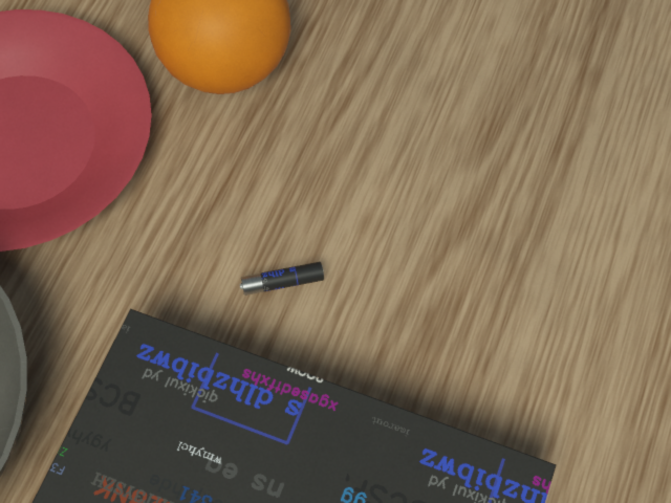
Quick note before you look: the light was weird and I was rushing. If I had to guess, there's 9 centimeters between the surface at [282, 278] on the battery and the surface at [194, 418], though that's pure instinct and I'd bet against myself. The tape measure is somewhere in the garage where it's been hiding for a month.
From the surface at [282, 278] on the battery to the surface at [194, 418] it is 10 centimeters.
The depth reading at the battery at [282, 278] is 59 centimeters.
